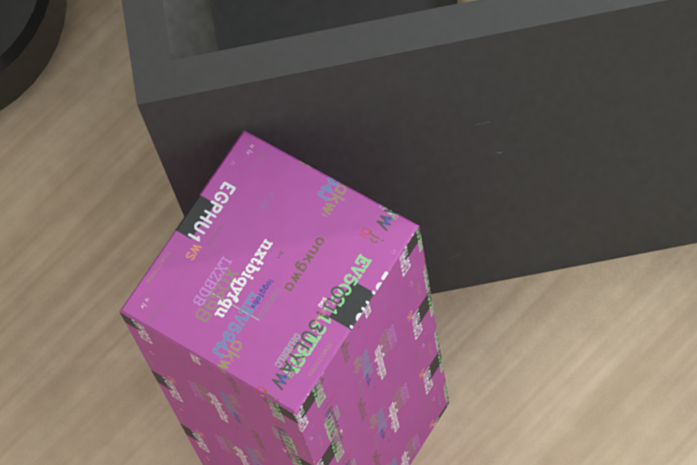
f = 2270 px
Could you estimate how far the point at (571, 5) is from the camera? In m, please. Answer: 0.729
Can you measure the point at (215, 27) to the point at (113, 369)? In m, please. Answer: 0.16
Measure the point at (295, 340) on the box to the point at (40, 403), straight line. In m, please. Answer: 0.234
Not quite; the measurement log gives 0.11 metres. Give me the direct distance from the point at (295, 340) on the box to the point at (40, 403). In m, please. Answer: 0.11
